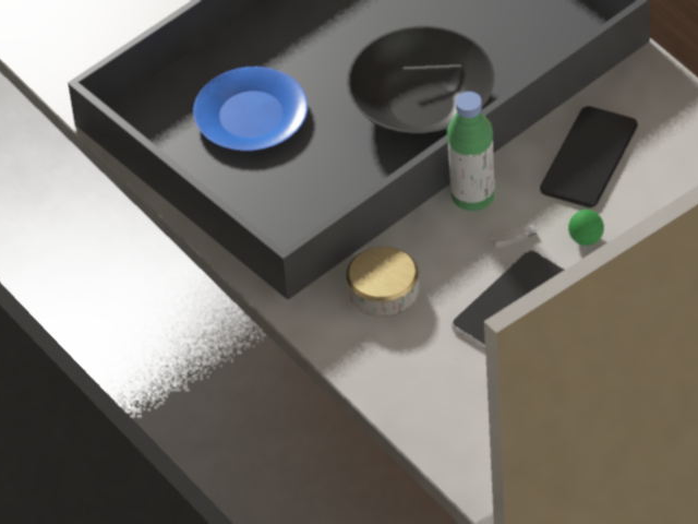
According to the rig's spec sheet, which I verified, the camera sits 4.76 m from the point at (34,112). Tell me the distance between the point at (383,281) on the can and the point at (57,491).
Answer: A straight line from the point at (383,281) on the can to the point at (57,491) would be 0.39 m long.
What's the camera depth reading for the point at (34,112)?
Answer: The camera is separated from the point at (34,112) by 4.76 m.
